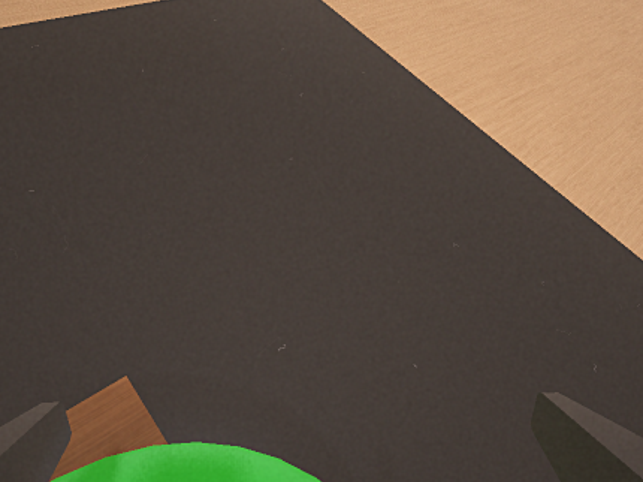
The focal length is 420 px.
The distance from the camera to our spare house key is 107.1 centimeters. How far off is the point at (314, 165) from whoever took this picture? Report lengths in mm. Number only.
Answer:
338
